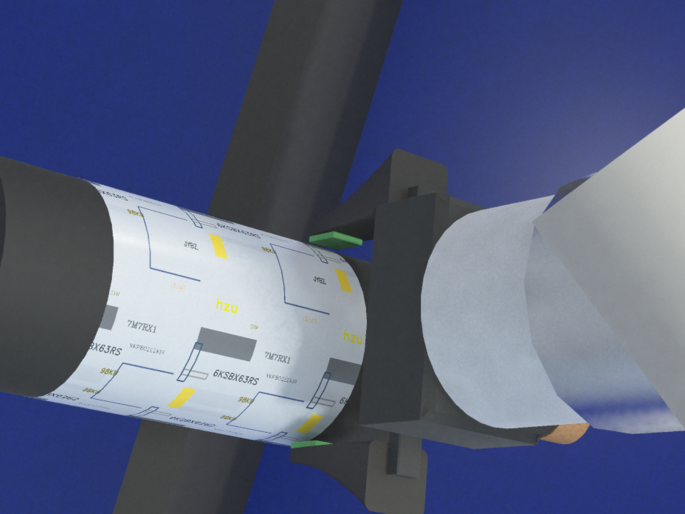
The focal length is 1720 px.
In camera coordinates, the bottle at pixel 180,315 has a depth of 0.572 metres.
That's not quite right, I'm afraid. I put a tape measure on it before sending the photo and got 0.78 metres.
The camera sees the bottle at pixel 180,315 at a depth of 0.78 metres.
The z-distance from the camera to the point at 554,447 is 2.396 metres.
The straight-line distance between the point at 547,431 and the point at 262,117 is 0.244 metres.
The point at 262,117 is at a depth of 0.984 metres.
